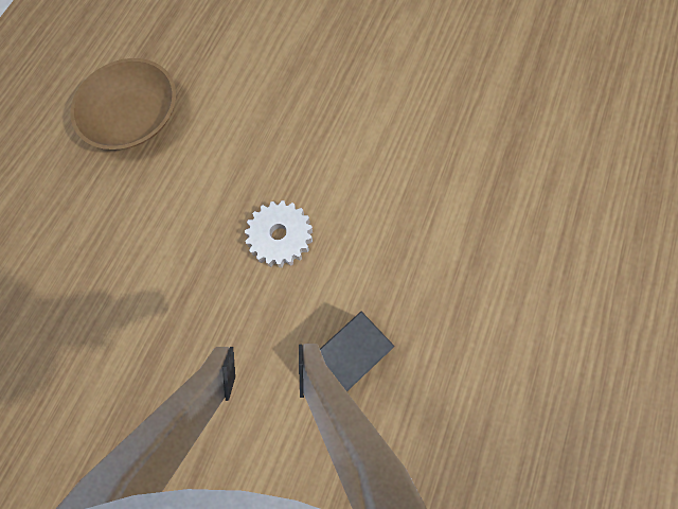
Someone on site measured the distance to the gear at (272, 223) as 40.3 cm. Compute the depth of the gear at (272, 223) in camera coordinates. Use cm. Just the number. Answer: 40.3
